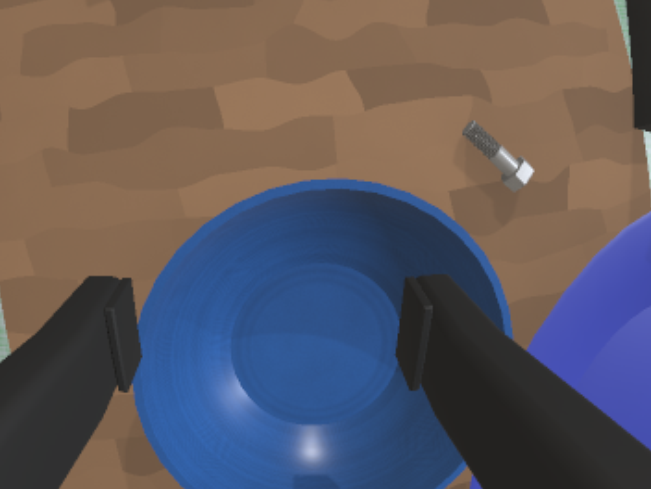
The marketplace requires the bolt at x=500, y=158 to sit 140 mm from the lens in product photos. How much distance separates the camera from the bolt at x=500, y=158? ~184 mm.
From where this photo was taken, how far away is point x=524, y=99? ~194 mm.
